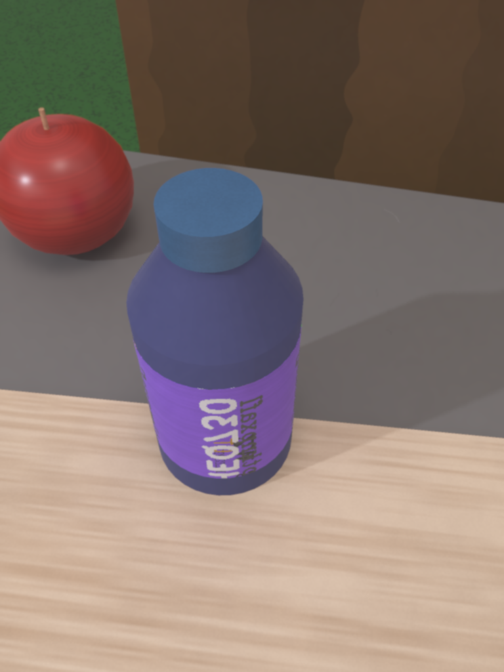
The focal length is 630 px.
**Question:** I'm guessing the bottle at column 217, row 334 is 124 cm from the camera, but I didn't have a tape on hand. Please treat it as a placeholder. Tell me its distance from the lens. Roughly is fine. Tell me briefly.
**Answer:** It's about 18 cm away.

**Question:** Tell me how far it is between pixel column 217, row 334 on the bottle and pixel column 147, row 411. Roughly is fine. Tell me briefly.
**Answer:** My estimate is 11 cm.

